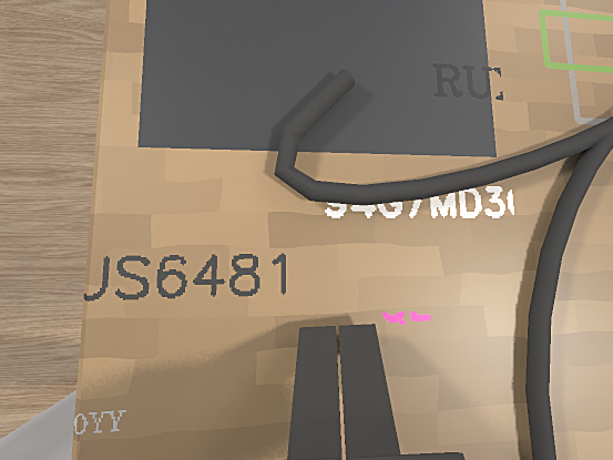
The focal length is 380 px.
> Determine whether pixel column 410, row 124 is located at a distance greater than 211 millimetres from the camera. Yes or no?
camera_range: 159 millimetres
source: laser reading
no
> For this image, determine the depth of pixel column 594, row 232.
163 millimetres
